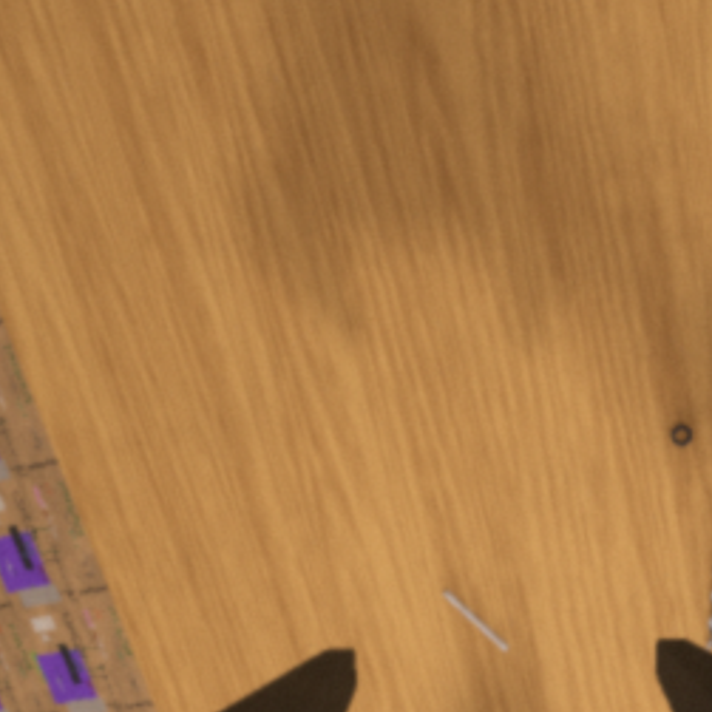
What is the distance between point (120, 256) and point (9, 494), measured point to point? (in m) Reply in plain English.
The vector from point (120, 256) to point (9, 494) has a length of 1.11 m.

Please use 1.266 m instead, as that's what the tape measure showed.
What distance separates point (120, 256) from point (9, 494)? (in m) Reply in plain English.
The segment joining point (120, 256) and point (9, 494) has a length of 1.266 m.

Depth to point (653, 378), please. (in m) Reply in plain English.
In camera coordinates, point (653, 378) has a depth of 0.339 m.

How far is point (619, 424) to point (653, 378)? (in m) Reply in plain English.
The vector from point (619, 424) to point (653, 378) has a length of 0.031 m.

